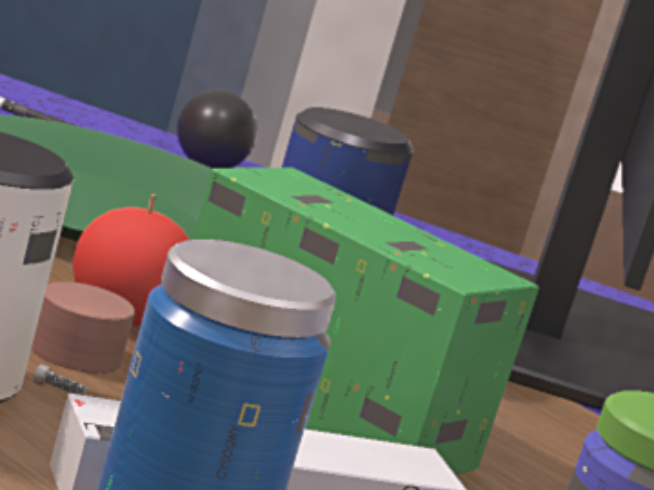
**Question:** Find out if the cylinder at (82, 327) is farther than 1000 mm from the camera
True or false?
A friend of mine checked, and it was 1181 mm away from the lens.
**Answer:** true

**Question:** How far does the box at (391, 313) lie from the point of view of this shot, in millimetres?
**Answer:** around 1158 mm

